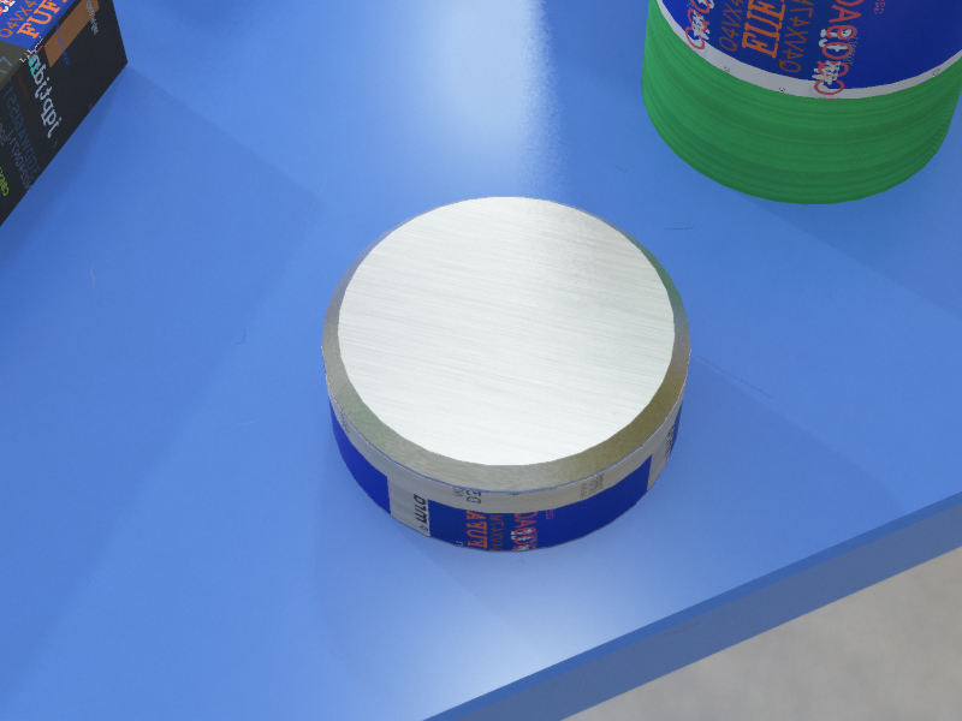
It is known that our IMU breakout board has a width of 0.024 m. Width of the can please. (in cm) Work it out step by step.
Distance from the camera ≈ 37.3 cm
Edge pixels: (325, 374), (686, 374)
Apparent size = 686 - 325 = 361 px
Focal length ≈ 1650 px
Real size = distance from the camera × apparent size / focal length = 37.3 × 361 / 1650 = 8.2 cm
